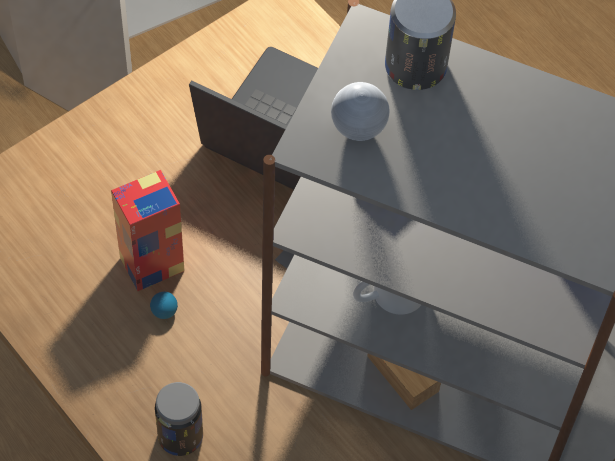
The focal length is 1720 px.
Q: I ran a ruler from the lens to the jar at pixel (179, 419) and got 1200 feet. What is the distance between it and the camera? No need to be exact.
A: About 8 feet, going by the photo. Is 1200 feet a typo?
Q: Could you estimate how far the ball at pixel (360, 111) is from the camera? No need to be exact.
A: 6 feet
